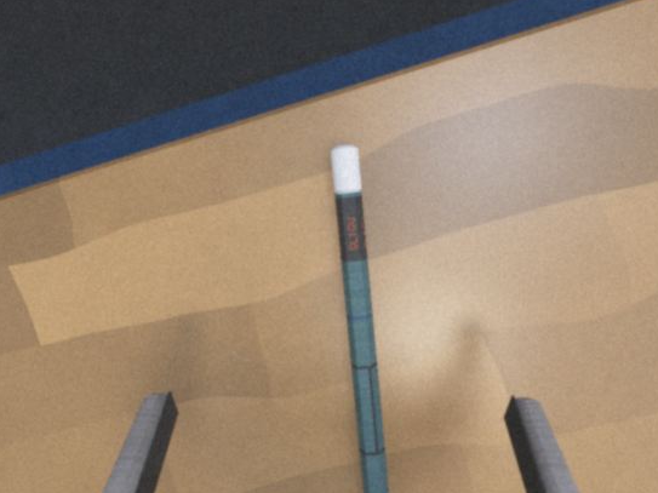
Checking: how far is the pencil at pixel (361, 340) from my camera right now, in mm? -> Approximately 155 mm.
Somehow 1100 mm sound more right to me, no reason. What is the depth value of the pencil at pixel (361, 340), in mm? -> 155 mm from the camera.
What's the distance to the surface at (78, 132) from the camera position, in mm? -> About 1006 mm from the camera.
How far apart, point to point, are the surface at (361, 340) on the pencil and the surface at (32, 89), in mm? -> About 796 mm, straight-line.
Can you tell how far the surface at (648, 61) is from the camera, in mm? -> Its depth is about 149 mm.
